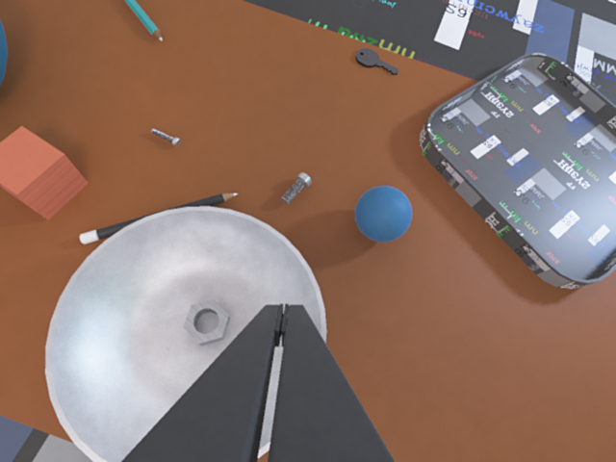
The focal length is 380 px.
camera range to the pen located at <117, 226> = 27.2 cm.
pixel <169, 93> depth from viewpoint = 33.3 cm.
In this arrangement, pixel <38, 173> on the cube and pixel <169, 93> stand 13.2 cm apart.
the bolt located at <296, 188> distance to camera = 29.9 cm.
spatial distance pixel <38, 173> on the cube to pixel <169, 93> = 13.2 cm.
